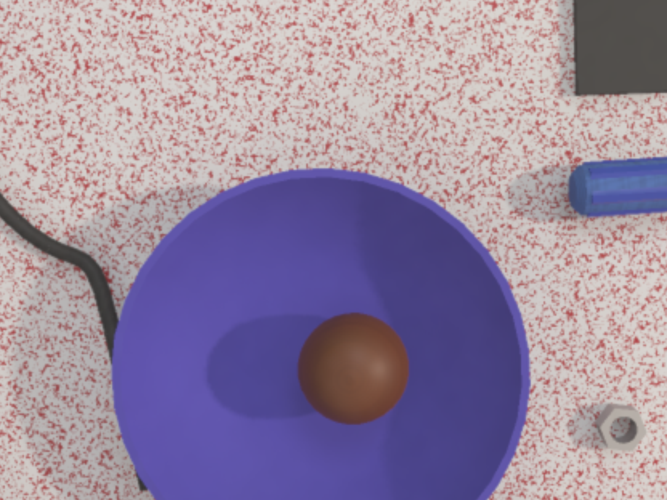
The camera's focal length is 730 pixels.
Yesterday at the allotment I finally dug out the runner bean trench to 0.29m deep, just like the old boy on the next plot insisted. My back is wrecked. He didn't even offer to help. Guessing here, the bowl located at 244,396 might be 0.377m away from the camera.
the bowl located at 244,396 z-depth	0.286m.
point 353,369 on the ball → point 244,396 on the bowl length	0.062m.
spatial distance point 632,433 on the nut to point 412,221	0.121m.
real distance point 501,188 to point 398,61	0.062m.
